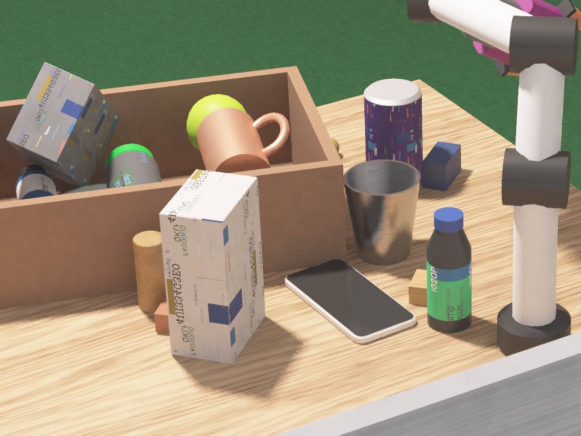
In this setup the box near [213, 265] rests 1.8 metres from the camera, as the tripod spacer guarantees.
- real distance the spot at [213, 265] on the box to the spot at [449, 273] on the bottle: 0.2 metres
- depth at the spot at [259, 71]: 2.1 metres
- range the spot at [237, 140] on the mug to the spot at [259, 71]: 0.2 metres
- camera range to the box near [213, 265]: 1.8 metres
